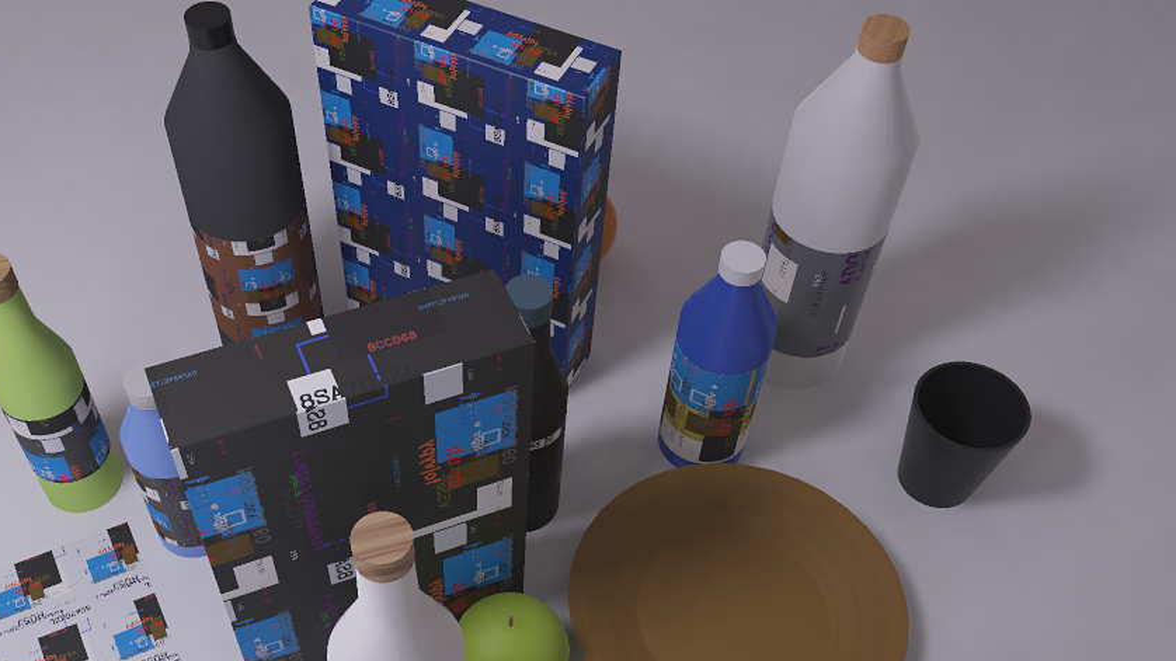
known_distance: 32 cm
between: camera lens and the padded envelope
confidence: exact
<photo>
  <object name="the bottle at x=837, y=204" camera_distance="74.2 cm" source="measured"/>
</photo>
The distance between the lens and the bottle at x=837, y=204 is 74.2 cm.
